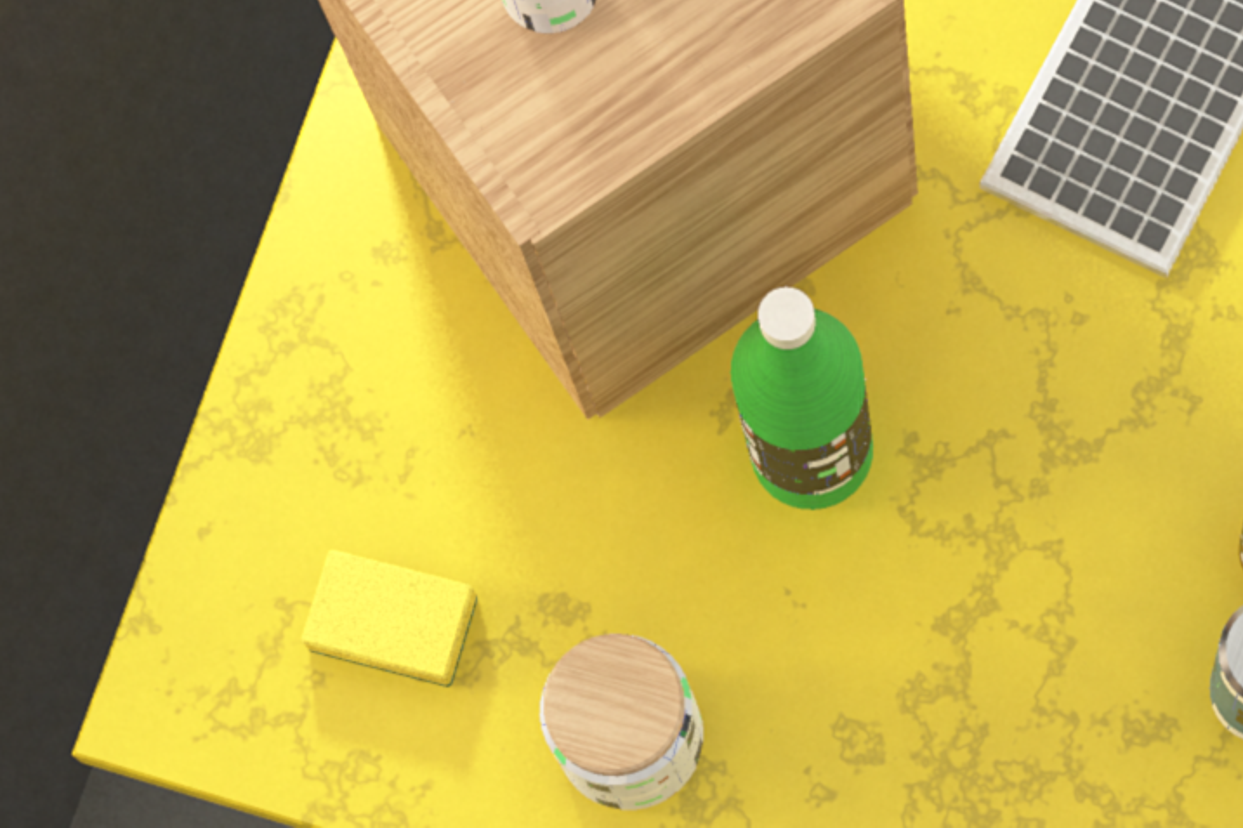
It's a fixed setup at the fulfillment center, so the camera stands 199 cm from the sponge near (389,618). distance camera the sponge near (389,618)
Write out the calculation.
Distance from the camera ≈ 199.0 cm (given)
Answer: 199.0 cm
